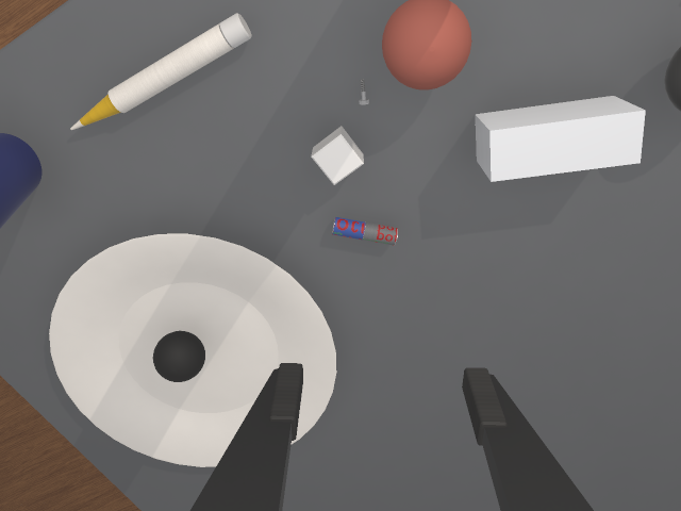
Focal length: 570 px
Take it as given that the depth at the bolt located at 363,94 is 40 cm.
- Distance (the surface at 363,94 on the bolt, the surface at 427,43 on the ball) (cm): 7
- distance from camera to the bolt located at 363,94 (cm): 40
